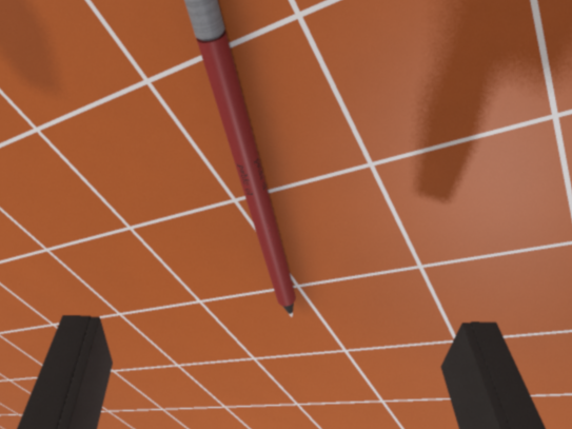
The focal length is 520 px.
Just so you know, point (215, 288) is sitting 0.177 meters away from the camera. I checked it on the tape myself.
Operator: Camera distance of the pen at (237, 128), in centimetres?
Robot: ~11.8 cm
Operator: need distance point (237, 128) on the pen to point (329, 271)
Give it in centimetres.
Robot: ~6 cm
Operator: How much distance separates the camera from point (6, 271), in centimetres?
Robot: ~19.5 cm
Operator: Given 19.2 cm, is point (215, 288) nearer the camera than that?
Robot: yes
